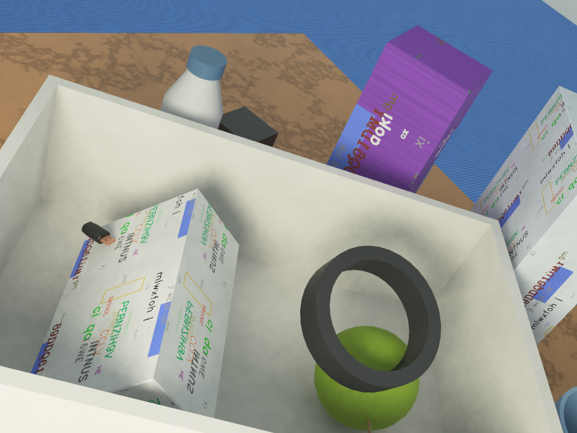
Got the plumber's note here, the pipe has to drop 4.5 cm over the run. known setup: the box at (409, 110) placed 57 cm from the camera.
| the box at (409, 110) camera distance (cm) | 57 |
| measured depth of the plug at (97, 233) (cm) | 46.5 |
